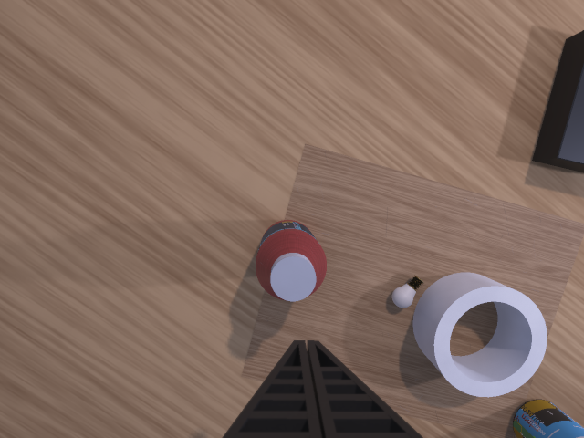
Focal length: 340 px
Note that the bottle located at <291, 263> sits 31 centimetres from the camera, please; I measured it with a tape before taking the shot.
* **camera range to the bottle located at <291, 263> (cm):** 31
